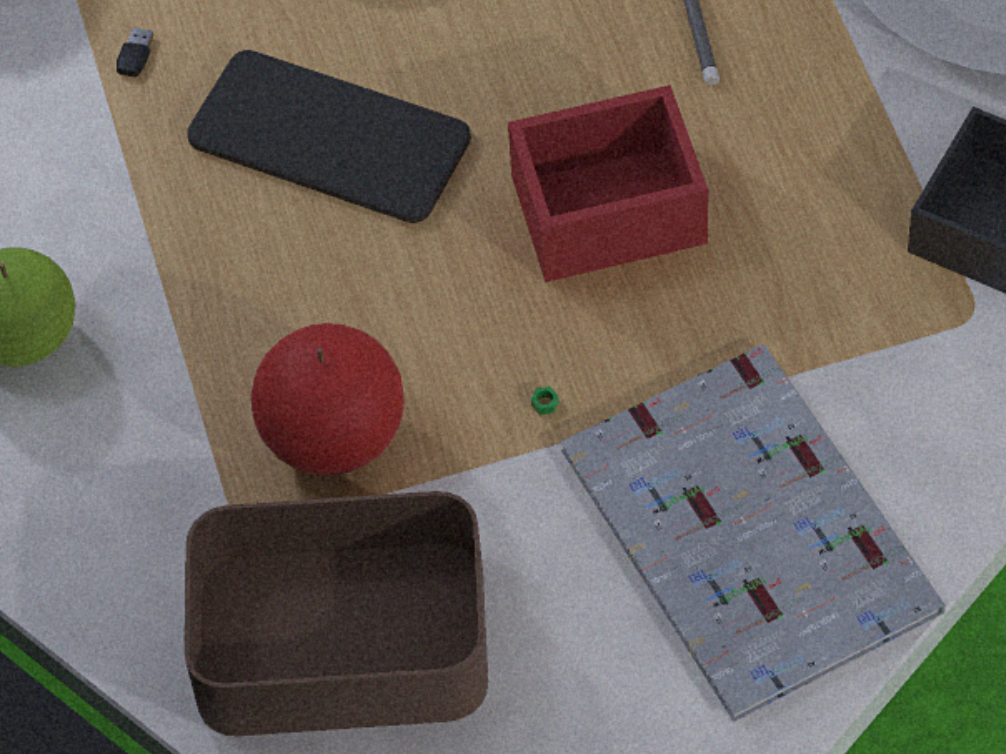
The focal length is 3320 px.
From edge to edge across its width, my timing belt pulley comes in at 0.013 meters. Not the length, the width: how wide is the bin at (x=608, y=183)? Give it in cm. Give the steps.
Distance ≈ 177.1 cm
Opposite edges: (520, 203), (696, 161)
Apparent span = √((696 − 520)² + (203 − 161)²) = 181 px
Physical span = distance × apparent span ÷ focal length = 177.1 × 181 ÷ 3320 = 9.7 cm
